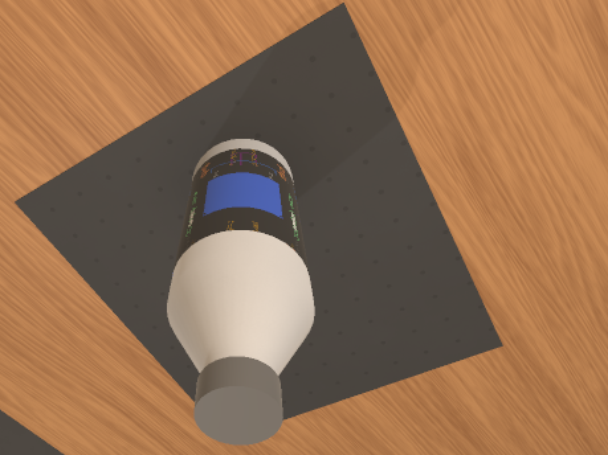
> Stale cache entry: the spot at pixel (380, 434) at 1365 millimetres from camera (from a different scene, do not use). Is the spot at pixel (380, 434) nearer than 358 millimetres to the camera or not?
no
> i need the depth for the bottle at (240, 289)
193 millimetres
